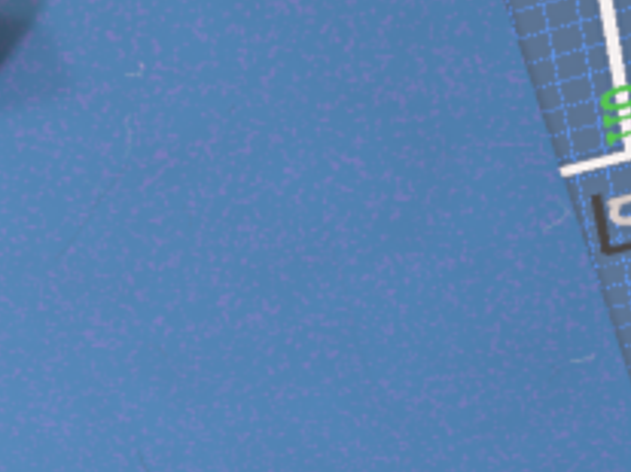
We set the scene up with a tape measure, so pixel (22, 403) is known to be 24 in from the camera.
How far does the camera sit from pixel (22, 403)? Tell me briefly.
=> You said it's 24 in.
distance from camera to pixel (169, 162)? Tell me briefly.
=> That's 21 in.
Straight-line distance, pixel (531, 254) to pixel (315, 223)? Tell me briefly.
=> Straight line: 3 in.
